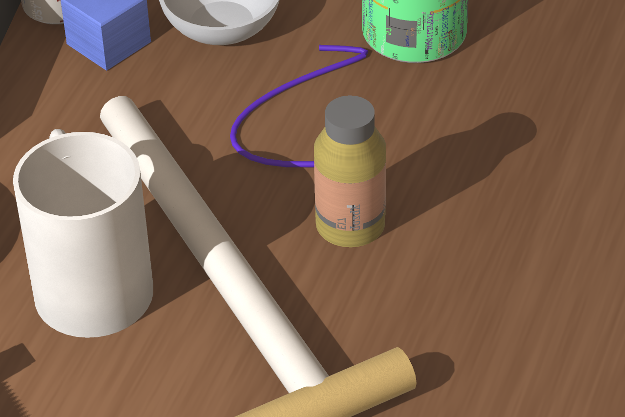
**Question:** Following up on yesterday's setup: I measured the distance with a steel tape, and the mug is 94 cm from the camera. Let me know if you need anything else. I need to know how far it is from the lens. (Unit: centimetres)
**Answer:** 94

